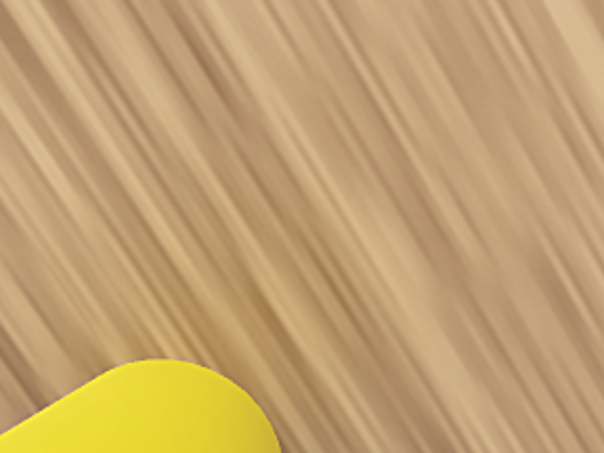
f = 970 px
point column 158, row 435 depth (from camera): 7.5 inches
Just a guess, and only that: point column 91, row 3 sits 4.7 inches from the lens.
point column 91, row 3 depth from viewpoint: 9.5 inches
